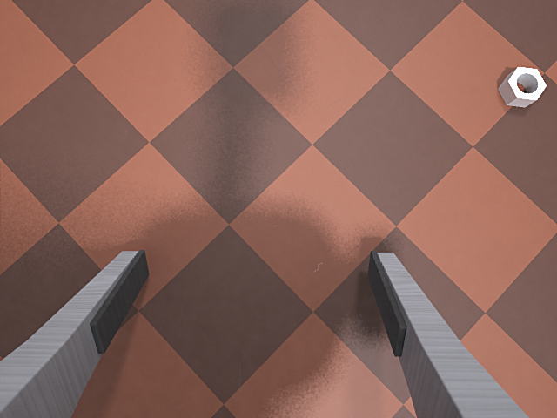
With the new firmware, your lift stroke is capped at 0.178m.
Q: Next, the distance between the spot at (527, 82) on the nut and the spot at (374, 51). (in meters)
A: 0.061
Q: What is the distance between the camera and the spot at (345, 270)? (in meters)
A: 0.136
